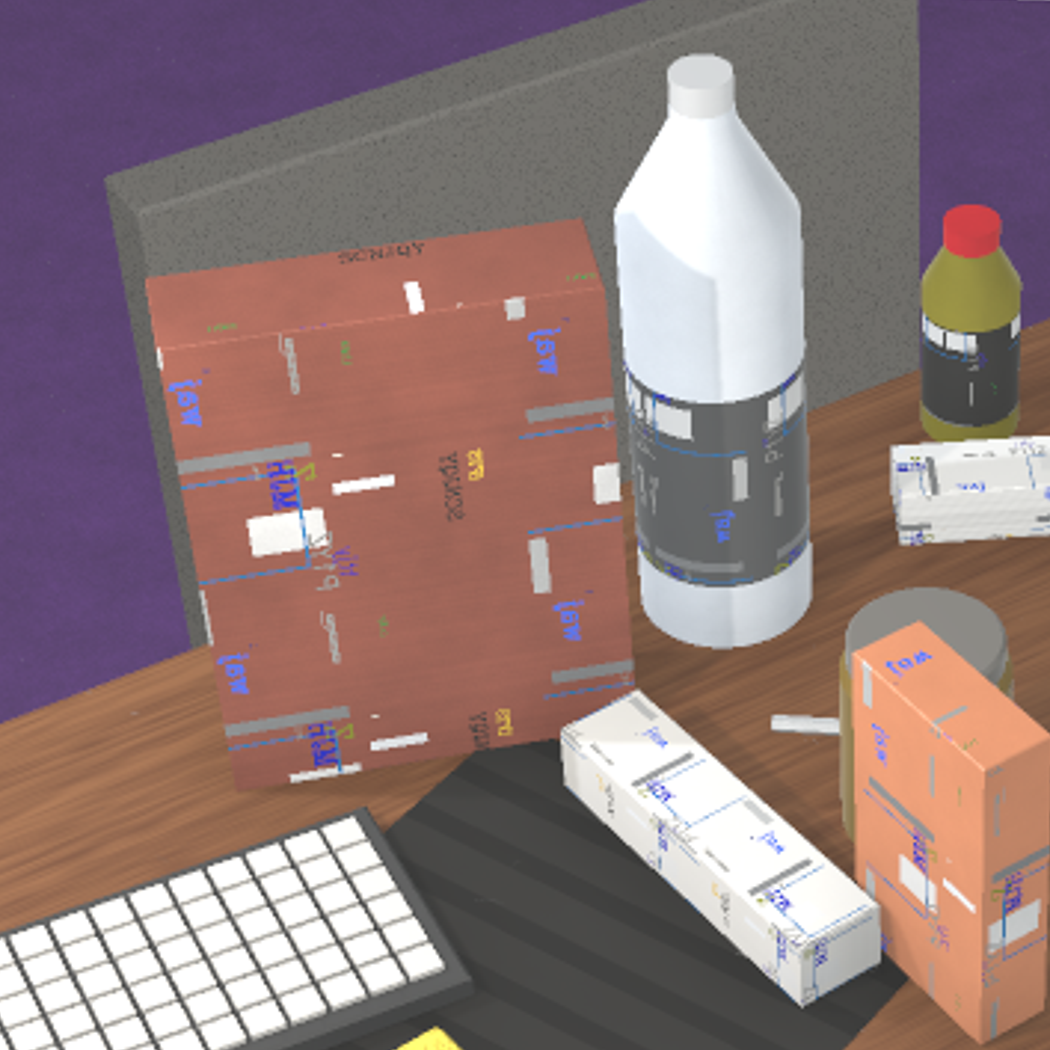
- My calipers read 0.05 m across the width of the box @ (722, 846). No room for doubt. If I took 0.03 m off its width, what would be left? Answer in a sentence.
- That comes to 0.02 m.
